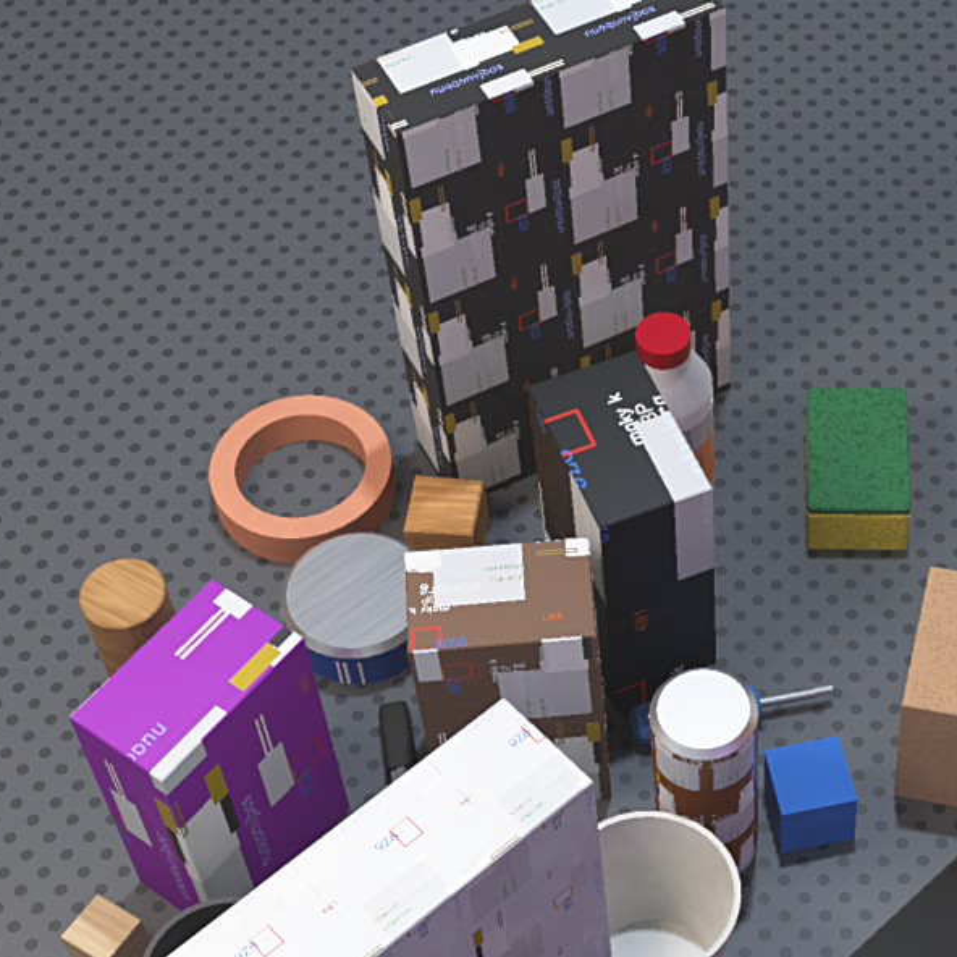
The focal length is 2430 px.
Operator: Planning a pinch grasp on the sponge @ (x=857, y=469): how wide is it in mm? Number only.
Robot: 58
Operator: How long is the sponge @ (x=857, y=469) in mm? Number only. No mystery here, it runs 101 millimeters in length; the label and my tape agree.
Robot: 101
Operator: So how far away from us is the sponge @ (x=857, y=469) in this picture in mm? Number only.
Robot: 1455
